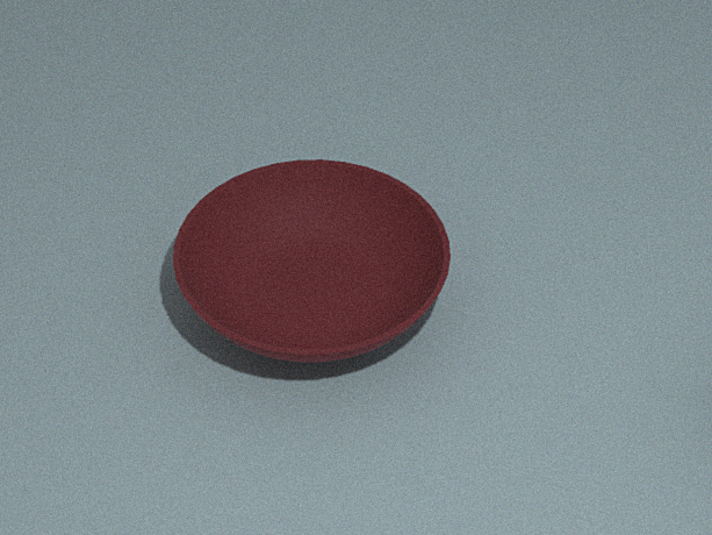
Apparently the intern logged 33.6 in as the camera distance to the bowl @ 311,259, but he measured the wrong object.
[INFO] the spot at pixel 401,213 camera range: 36.7 in
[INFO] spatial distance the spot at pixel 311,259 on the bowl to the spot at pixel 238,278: 1.5 in
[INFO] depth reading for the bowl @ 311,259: 36.8 in
